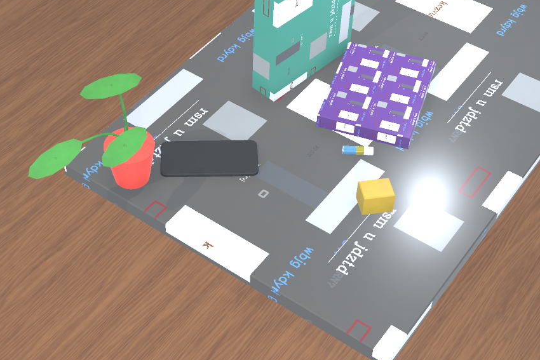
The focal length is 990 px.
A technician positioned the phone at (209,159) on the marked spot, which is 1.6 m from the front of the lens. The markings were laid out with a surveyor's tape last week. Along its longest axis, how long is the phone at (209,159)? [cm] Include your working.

Depth: about 160.0 cm (given)
Opposite edges: (160, 159), (257, 157)
Size in the image = sqrt((257 - 160)^2 + (159 - 157)^2) = 97 px
Physical size = depth * size in the image / focal length = 160.0 * 97 / 990 = 15.7 cm
